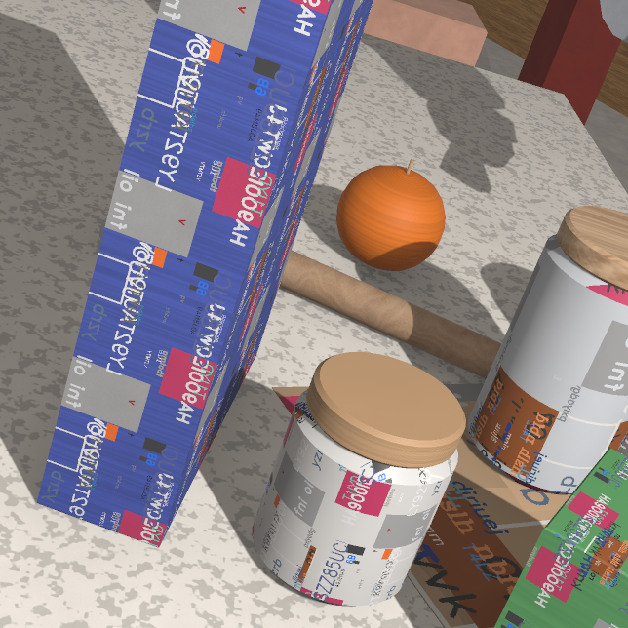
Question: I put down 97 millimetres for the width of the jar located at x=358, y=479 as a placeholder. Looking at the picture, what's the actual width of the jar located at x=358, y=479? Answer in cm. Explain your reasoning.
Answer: Distance ≈ 55.6 cm
Edge pixels: (280, 446), (434, 513)
Span in pixels = √((434 - 280)² + (513 - 446)²) = 168 px
Focal length ≈ 1270 px
Real span = distance × span in pixels / focal length = 55.6 × 168 / 1270 = 7.4 cm
